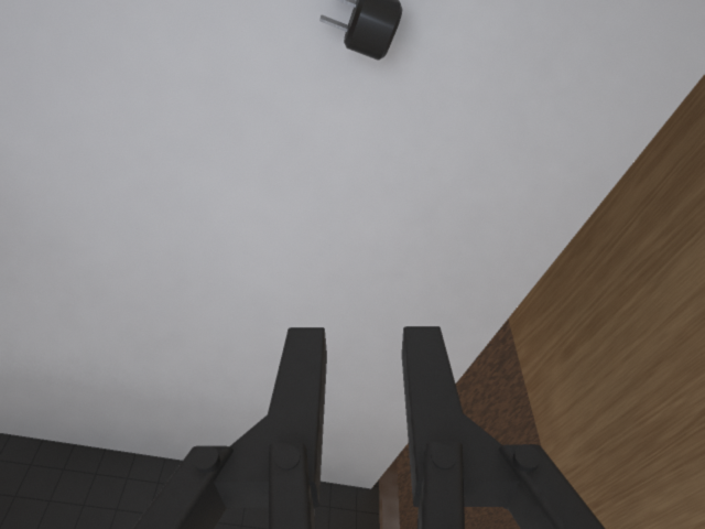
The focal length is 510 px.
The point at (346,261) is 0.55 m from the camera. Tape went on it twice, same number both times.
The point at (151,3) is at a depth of 0.374 m.
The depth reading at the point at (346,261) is 0.55 m.
